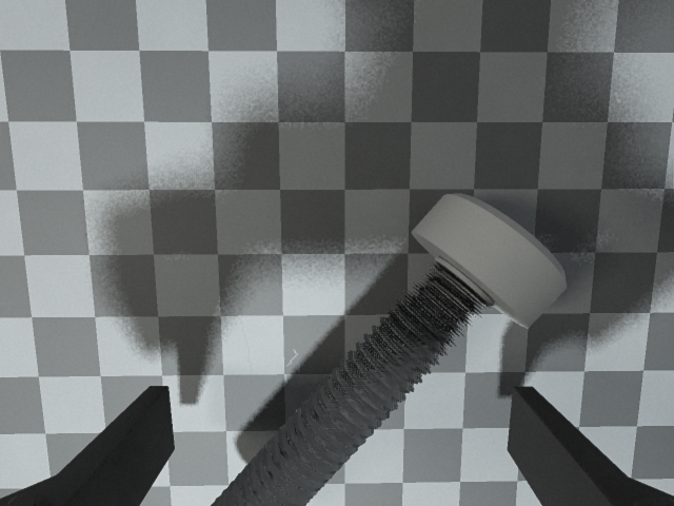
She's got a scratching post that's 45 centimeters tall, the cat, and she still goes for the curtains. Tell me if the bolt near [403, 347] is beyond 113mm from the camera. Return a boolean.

False

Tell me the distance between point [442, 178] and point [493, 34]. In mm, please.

44mm.

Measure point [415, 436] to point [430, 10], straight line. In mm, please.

135mm.

